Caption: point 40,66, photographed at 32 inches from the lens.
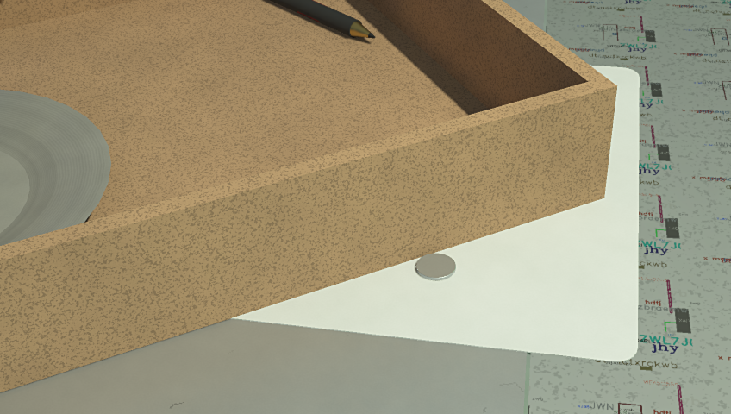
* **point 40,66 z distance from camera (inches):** 32
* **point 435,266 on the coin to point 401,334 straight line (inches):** 2.2
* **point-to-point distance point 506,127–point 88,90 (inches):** 12.9
